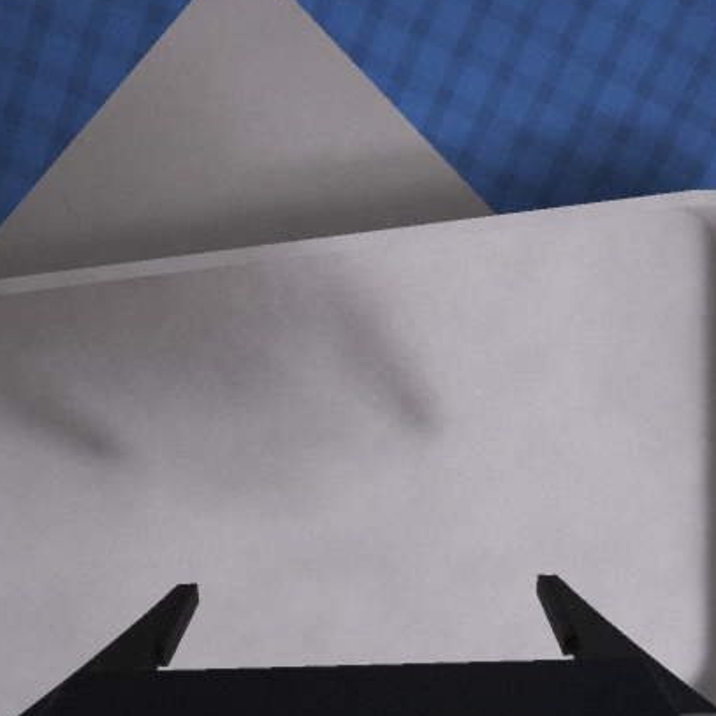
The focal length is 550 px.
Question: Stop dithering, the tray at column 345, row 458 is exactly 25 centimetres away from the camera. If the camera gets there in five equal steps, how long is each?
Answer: 5 centimetres

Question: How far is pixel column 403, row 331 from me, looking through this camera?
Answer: 23.8 centimetres

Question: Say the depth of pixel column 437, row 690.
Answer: 11.6 centimetres

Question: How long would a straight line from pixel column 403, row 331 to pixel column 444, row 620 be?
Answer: 14.5 centimetres

